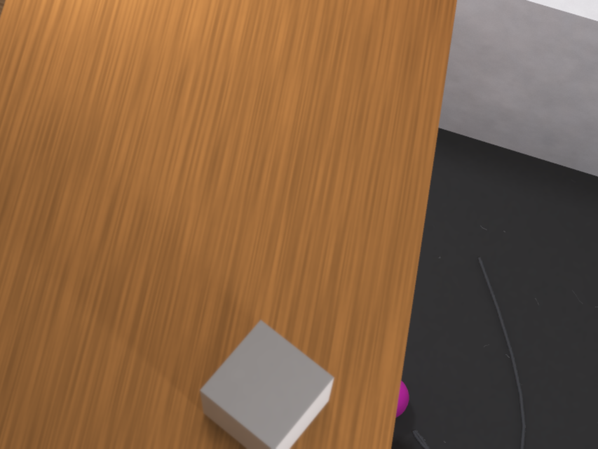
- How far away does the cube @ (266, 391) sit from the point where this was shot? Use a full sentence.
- In camera coordinates, the cube @ (266, 391) has a depth of 40.5 centimetres.
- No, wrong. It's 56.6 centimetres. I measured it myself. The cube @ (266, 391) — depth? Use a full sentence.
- The cube @ (266, 391) is at a depth of 56.6 centimetres.
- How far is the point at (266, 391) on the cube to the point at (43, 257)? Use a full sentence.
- The Euclidean distance from the point at (266, 391) on the cube to the point at (43, 257) measures 15.1 centimetres.
